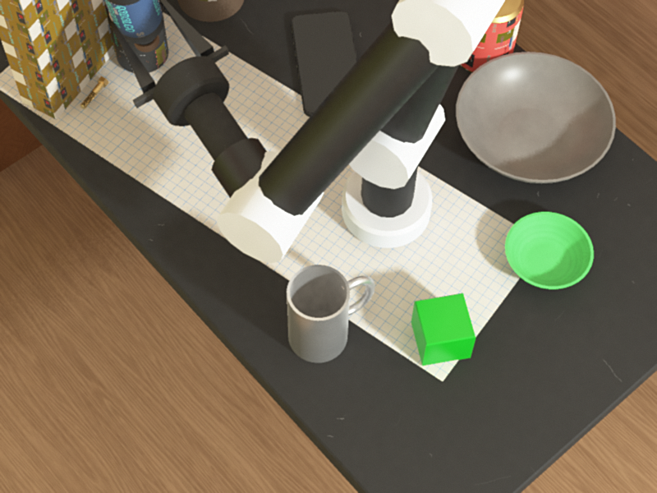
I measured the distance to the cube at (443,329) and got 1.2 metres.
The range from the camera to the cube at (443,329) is 1.2 metres.
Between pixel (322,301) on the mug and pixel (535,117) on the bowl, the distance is 0.3 metres.
